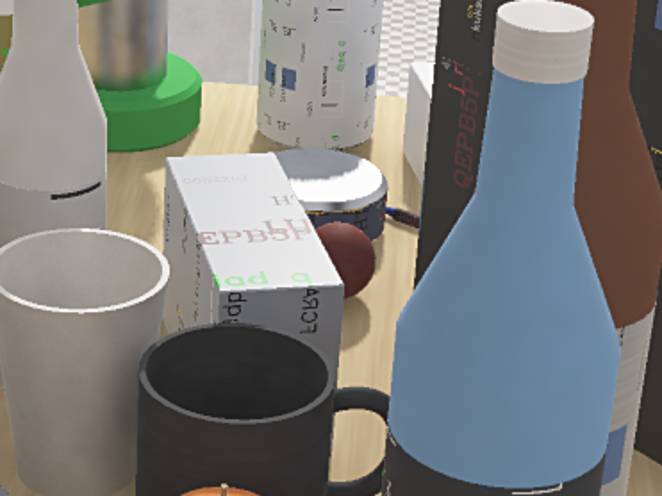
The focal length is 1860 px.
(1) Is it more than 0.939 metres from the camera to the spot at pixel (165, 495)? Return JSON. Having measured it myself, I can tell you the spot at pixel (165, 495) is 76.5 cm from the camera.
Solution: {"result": false}
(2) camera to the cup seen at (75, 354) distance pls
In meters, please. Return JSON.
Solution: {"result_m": 0.779}
